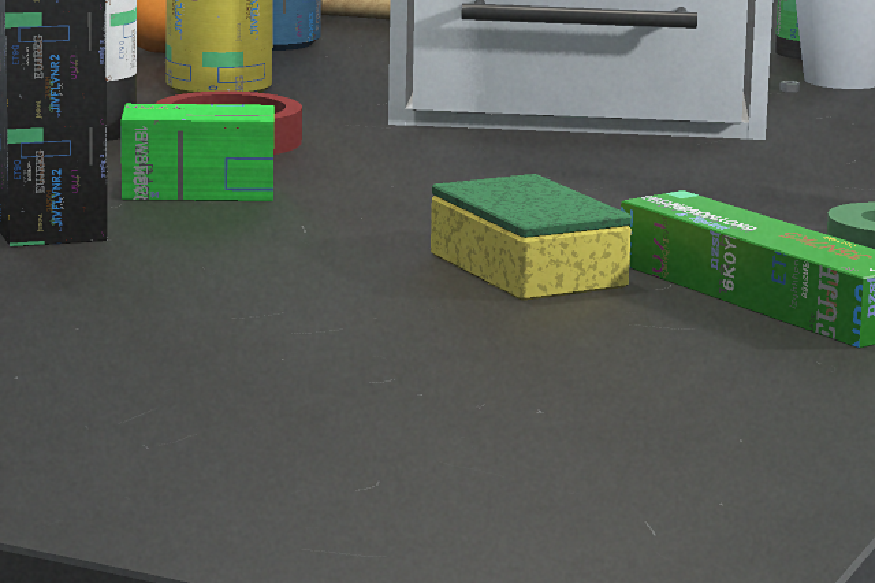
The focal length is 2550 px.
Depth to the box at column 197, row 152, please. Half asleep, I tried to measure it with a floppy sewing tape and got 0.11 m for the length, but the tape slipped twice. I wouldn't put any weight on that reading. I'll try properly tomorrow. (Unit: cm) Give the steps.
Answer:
Real span ≈ 8.9 cm
Edge pixels: (122, 152), (272, 152)
Span in pixels = 272 - 122 = 150 px
Depth = focal length × real span / span in pixels = 2550 × 8.9 / 150 = 151.3 cm
